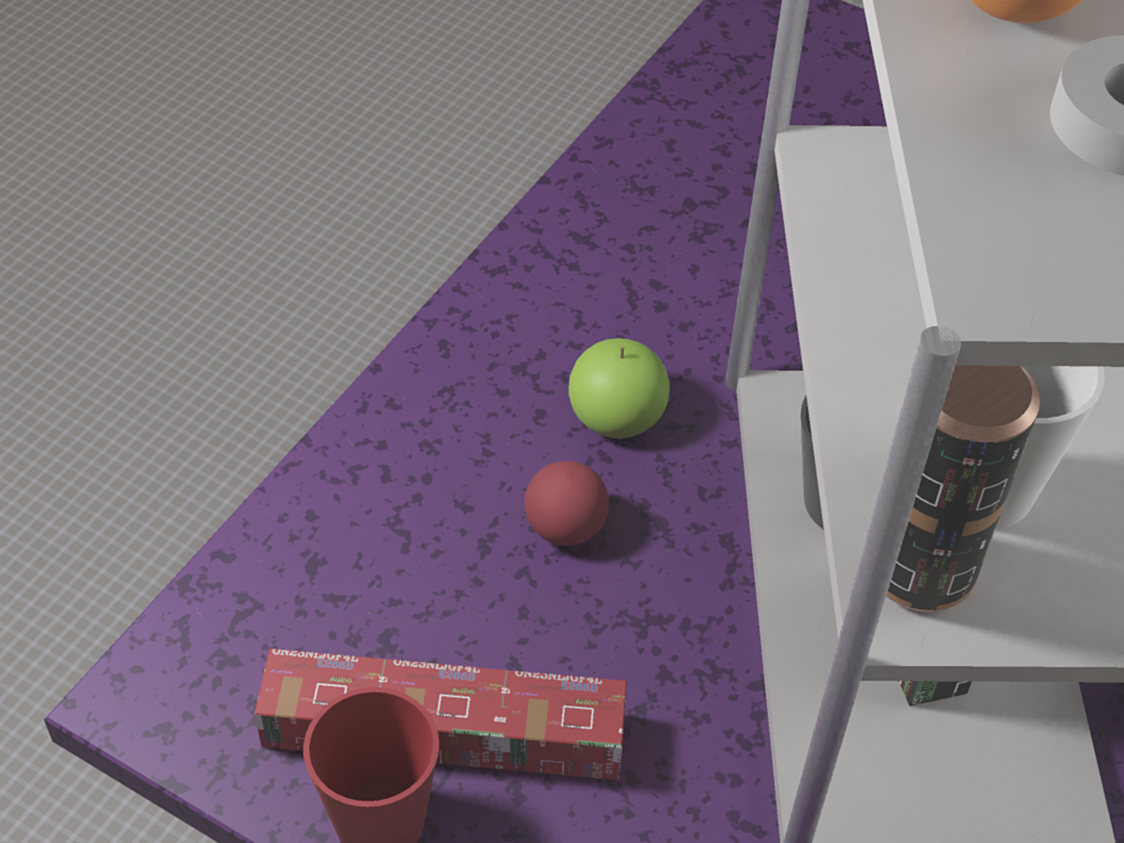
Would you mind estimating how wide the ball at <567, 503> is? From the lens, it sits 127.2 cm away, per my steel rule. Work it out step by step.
Depth ≈ 127.2 cm (as stated)
Edge pixels: (525, 503), (608, 503)
Size in the image = 608 - 525 = 83 px
Focal length ≈ 1750 px
True size = depth * size in the image / focal length = 127.2 * 83 / 1750 = 6.0 cm
